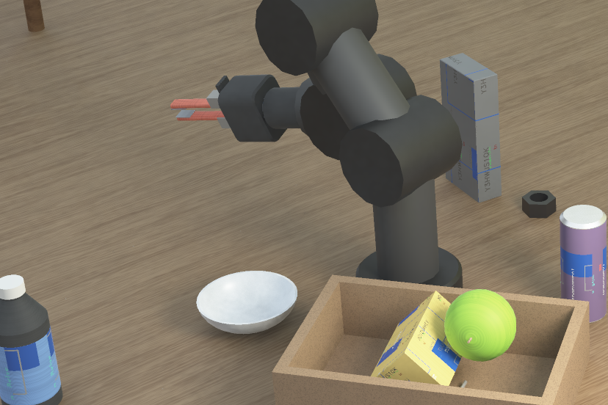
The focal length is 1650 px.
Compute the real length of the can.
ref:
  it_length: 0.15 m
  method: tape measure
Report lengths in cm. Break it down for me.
Physical span = 15.0 cm, as given
No estimate is needed, so the answer is 15.0 cm.
